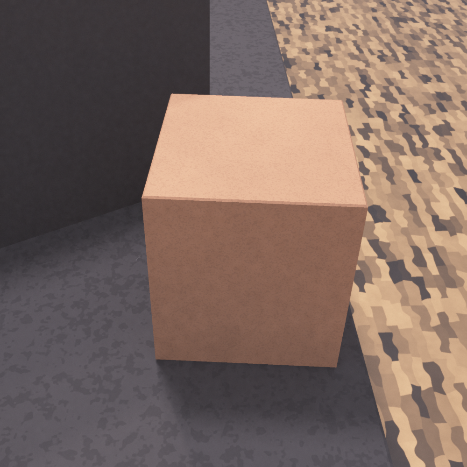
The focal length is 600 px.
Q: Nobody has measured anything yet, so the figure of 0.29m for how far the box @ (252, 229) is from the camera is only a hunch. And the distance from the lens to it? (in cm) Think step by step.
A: Actual size ≈ 9.0 cm
Endpoints: (144, 224), (362, 234)
Apparent size = √((362 - 144)² + (234 - 224)²) = 218 px
Depth = focal length × actual size / apparent size = 600 × 9.0 / 218 = 24.8 cm
